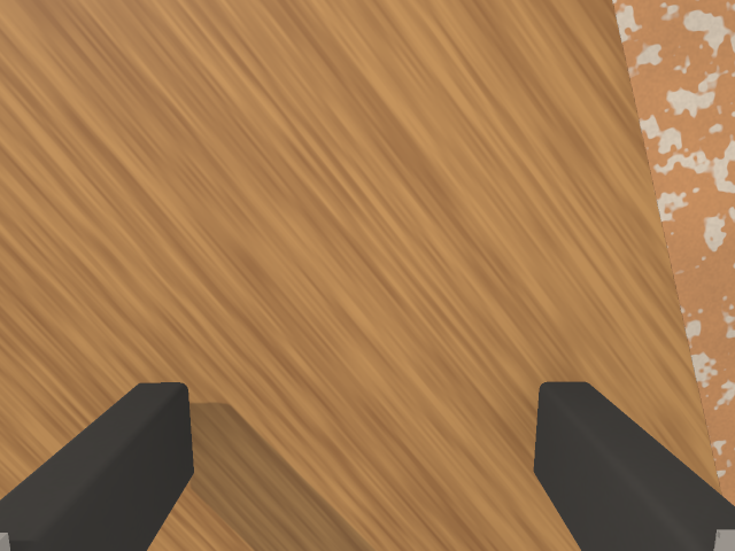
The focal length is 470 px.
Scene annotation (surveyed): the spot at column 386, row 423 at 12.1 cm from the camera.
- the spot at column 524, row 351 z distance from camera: 11.7 cm.
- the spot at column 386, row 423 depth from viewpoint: 12.1 cm.
